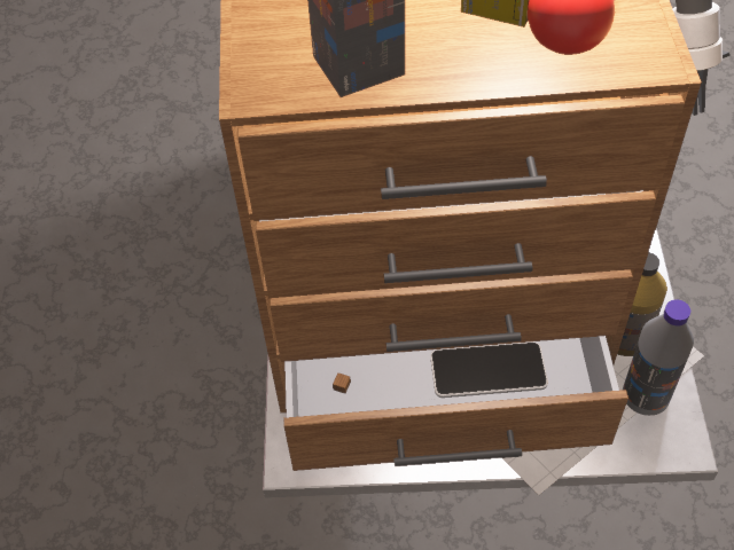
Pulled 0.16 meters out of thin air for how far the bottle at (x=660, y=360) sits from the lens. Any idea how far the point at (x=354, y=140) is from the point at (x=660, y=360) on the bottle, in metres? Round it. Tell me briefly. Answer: approx 0.54 meters
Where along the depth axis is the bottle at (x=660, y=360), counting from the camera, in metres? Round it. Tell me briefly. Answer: Somewhere near 1.27 meters.
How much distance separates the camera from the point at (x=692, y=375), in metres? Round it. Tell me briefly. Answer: The camera is 1.41 meters from the point at (x=692, y=375).
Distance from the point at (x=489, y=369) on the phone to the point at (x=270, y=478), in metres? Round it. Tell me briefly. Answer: They're about 0.33 meters apart.
